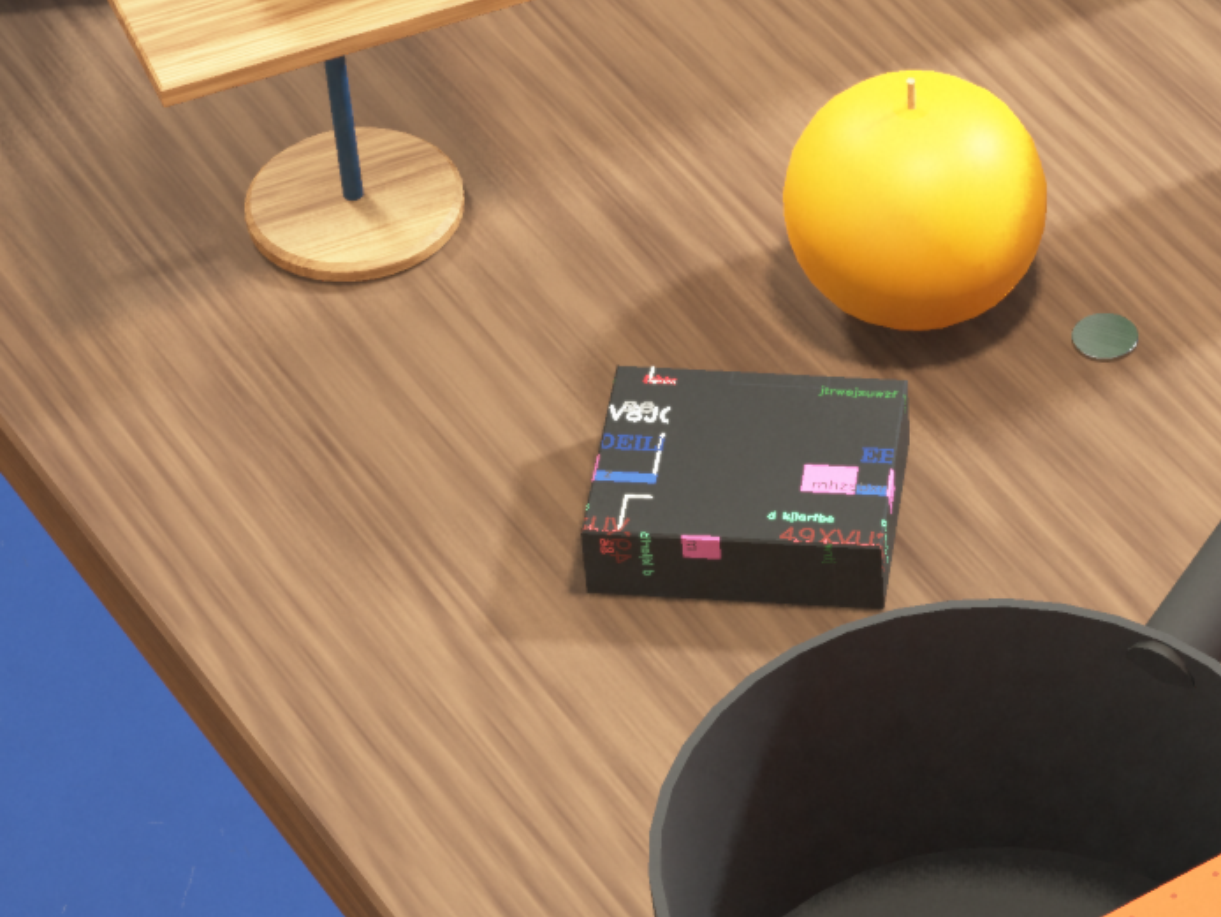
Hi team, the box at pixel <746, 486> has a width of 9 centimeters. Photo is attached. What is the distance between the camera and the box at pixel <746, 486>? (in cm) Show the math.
True size = 9.0 cm, as given
Edge pixels: (593, 478), (900, 495)
Size in pixels = √((900 − 593)² + (495 − 478)²) = 307 px
Focal length ≈ 5070 px
Distance from the camera = focal length × true size / size in pixels = 5070 × 9.0 / 307 = 148.6 cm
